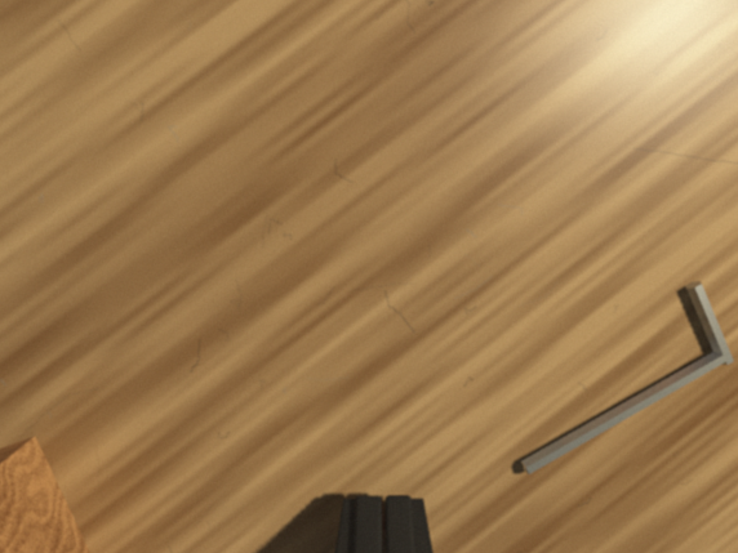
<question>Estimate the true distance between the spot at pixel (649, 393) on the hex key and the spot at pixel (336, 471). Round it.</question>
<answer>3 inches</answer>
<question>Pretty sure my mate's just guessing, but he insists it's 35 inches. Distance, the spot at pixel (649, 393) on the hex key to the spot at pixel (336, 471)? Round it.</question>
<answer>3 inches</answer>
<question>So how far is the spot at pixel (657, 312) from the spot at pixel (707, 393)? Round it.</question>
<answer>1 inch</answer>
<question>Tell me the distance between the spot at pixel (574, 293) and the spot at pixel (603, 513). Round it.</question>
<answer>2 inches</answer>
